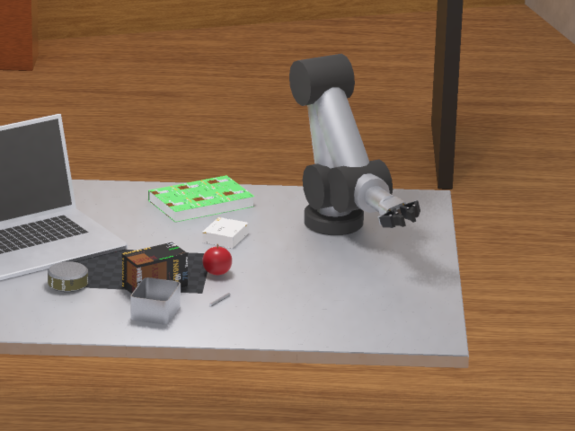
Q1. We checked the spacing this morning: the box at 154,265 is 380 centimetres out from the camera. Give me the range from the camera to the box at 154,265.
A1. 380 centimetres.

